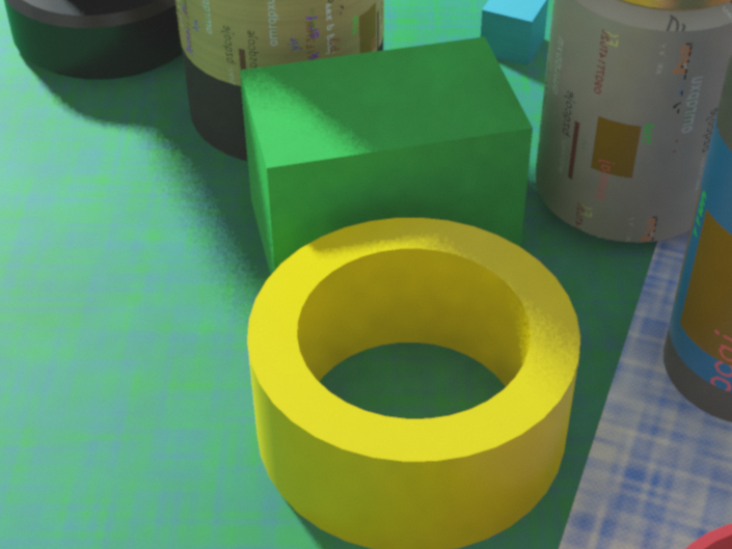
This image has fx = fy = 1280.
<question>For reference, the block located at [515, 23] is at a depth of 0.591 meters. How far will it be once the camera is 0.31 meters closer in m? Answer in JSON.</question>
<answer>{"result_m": 0.281}</answer>
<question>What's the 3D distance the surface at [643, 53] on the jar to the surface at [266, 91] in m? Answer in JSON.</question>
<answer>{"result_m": 0.139}</answer>
